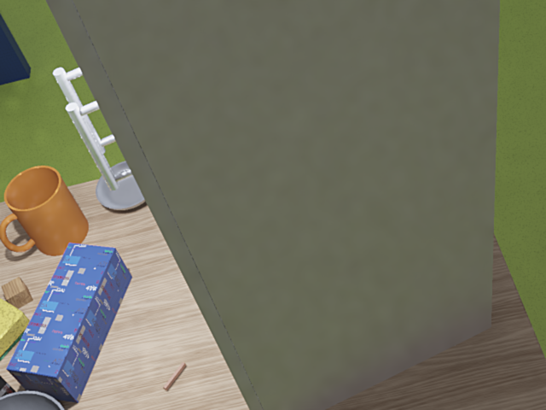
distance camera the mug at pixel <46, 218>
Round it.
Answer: About 44 inches.
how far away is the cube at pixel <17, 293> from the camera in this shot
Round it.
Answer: About 44 inches.
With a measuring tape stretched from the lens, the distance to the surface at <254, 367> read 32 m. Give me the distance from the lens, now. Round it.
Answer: About 32 inches, going by the photo. Is 32 m a typo?
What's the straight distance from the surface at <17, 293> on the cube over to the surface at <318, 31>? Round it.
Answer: About 29 inches.
